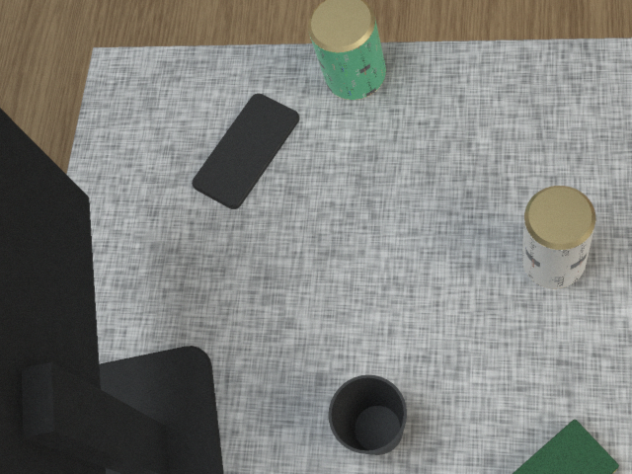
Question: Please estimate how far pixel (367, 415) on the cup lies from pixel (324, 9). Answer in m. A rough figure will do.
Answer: approx. 0.44 m

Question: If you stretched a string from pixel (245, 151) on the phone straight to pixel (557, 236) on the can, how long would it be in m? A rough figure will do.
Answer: approx. 0.4 m

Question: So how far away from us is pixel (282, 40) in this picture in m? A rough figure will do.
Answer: approx. 2.05 m

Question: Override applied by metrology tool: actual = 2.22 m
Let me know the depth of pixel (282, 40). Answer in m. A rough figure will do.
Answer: 2.22 m

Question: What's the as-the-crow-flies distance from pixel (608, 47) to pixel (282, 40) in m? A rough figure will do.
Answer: approx. 1.18 m

